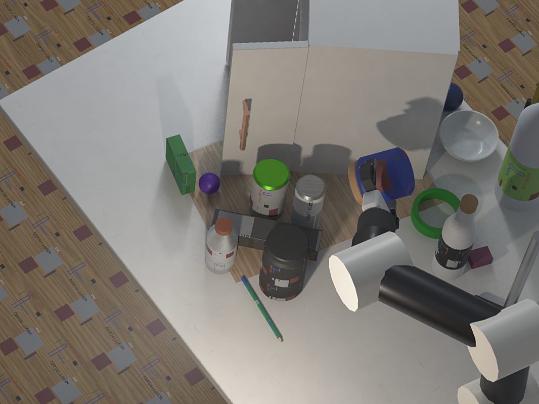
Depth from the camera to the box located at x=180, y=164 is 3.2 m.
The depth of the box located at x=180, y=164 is 3.2 m.
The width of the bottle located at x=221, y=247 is 0.05 m.
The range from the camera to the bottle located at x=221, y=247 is 3.09 m.
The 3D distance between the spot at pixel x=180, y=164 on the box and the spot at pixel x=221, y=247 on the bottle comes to 0.2 m.
